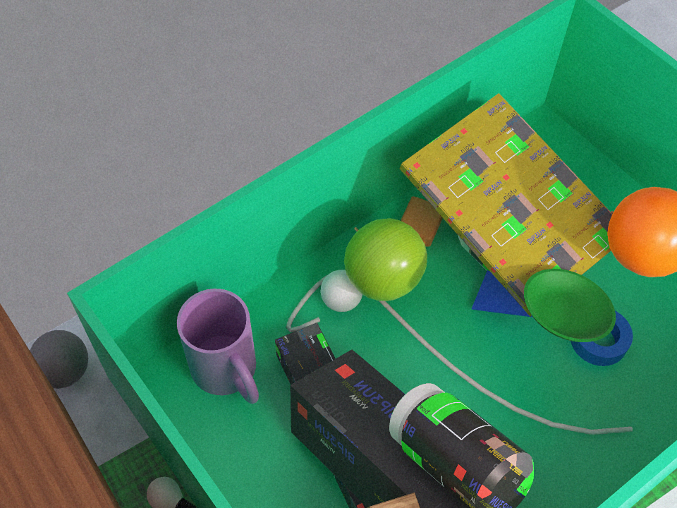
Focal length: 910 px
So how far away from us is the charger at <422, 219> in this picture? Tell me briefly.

Approximately 38.5 in.

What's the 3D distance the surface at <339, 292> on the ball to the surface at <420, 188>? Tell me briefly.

Looks like 5.2 in.

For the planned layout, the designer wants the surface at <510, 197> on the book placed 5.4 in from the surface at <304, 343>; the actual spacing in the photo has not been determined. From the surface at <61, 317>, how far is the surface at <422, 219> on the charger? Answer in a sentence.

My estimate is 45.7 in.

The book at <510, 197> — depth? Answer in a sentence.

It's roughly 34.2 in from the lens.

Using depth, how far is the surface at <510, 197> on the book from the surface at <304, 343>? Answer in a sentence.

It's about 9.5 in.

